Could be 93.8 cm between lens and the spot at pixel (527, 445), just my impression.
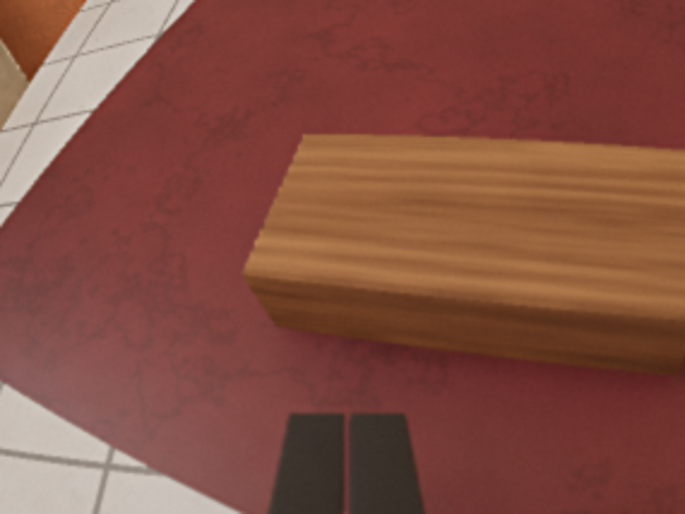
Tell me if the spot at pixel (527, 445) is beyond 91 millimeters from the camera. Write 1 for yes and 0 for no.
1
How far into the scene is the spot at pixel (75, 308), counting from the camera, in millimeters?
Around 197 millimeters.
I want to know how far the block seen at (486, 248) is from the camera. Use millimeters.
Around 138 millimeters.
